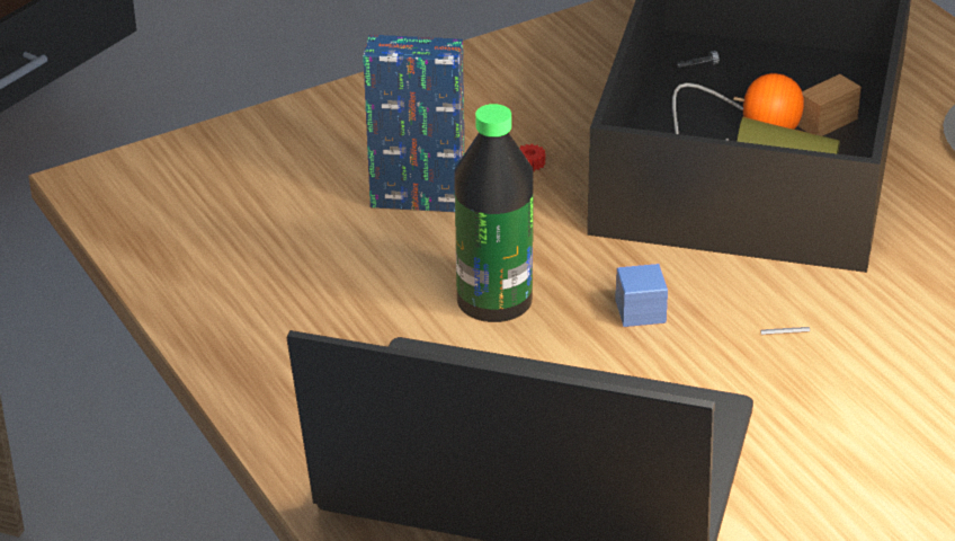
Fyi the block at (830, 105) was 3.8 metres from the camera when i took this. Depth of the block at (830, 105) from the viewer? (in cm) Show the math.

Depth: about 380.0 cm (given)
Answer: 380.0 cm
